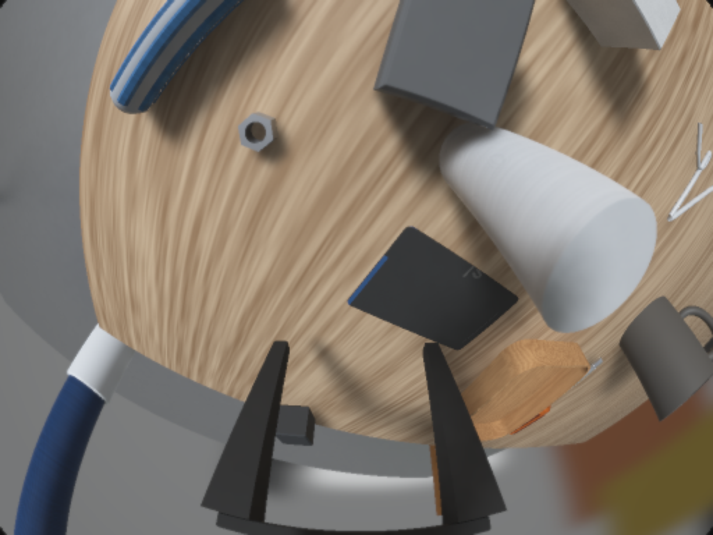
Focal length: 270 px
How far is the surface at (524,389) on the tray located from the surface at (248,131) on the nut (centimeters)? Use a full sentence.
The straight-line distance between the surface at (524,389) on the tray and the surface at (248,131) on the nut is 28.3 centimeters.
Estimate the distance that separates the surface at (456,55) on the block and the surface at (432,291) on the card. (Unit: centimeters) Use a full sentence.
Measured in 3D, the distance from the surface at (456,55) on the block to the surface at (432,291) on the card is 10.9 centimeters.
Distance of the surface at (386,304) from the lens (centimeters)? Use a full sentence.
The depth of the surface at (386,304) is 14.2 centimeters.
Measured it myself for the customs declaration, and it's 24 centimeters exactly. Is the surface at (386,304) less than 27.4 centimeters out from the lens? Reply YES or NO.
YES
